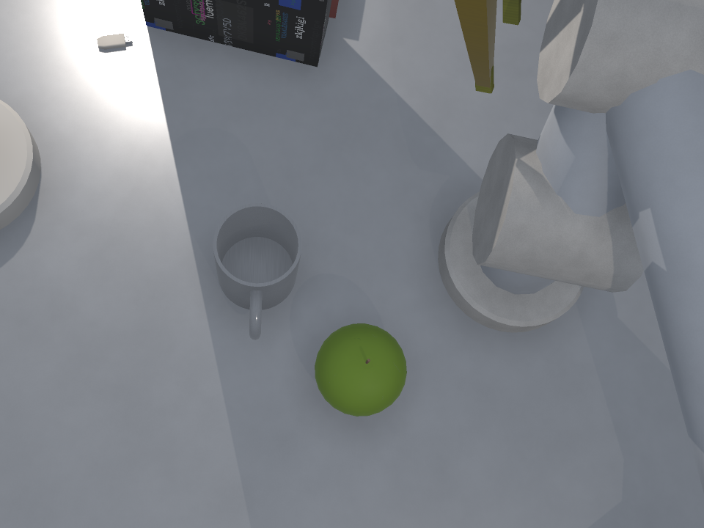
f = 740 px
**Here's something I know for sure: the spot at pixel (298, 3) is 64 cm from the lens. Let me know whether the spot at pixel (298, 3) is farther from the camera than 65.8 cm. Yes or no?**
no

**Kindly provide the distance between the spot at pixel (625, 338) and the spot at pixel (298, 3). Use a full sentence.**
Taking depth into account, the spot at pixel (625, 338) and the spot at pixel (298, 3) are 42.3 cm apart.

